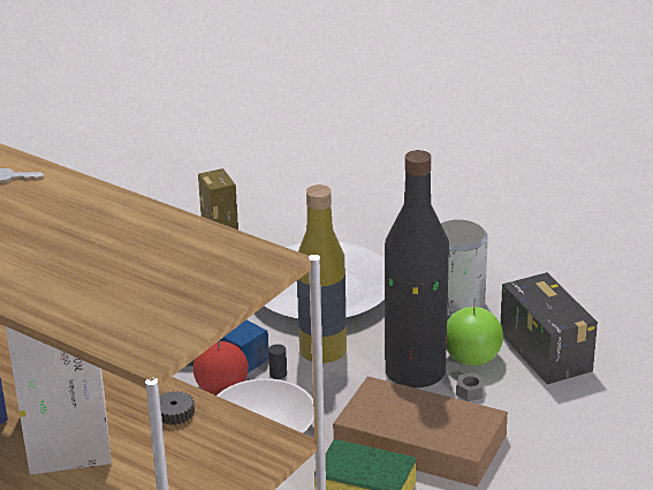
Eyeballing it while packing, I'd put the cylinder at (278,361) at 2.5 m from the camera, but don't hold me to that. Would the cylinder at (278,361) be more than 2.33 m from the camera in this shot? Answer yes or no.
no

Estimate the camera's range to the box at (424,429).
1.75 m

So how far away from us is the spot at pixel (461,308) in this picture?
2 m

